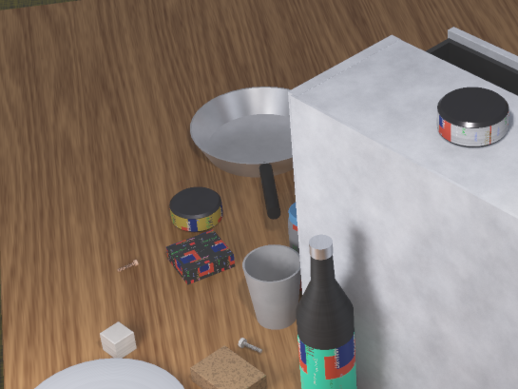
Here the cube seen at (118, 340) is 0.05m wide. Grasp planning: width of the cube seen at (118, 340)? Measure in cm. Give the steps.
Actual span = 5.0 cm (your figure)
No estimate is needed, so the answer is 5.0 cm.
